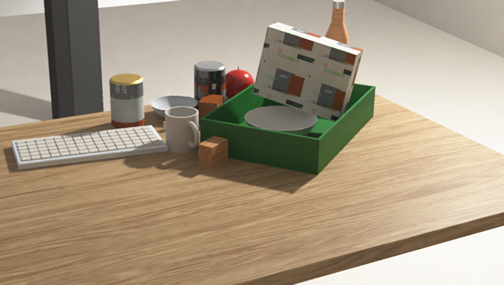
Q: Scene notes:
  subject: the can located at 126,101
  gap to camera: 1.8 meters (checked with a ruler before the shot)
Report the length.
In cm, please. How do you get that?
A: Distance = 180.0 cm (given)
Edges: (125, 73), (128, 127)
Apparent size = sqrt((128 - 125)^2 + (127 - 73)^2) = 54 px
Focal length: about 830 px
Actual size = distance * apparent size / focal length = 180.0 * 54 / 830 = 11.7 cm
